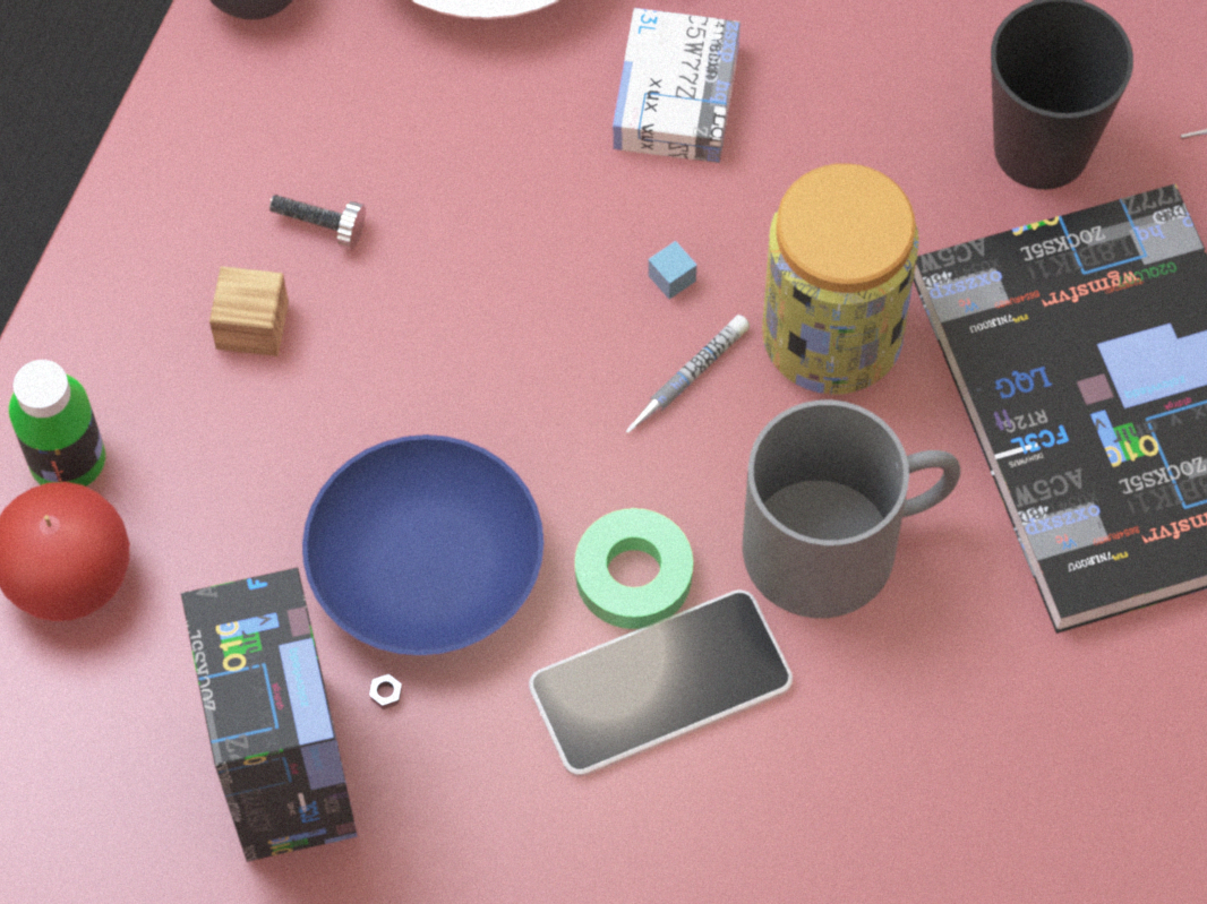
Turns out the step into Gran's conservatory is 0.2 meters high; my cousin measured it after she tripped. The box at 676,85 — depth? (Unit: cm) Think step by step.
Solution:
Real size ≈ 6.8 cm
Edges: (622, 76), (730, 94)
Size in pixels = √((730 − 622)² + (94 − 76)²) = 109 px
Focal length ≈ 3250 px
Depth = focal length × real size / size in pixels = 3250 × 6.8 / 109 = 202.8 cm
